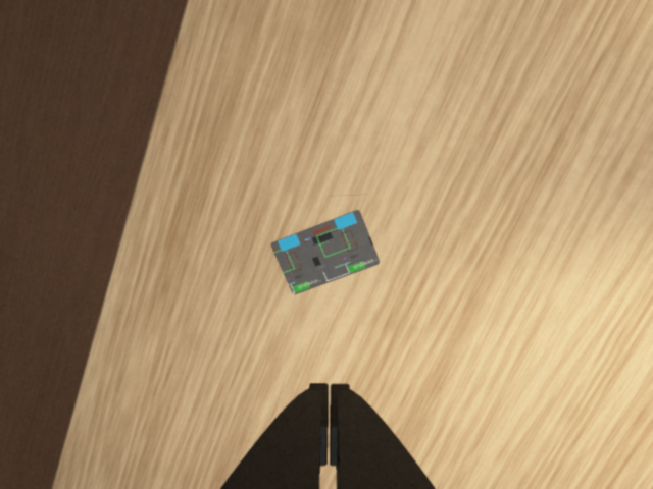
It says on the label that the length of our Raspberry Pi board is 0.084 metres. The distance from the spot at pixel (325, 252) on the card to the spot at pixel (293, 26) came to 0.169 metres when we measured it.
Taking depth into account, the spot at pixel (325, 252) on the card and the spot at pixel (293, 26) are 0.169 metres apart.
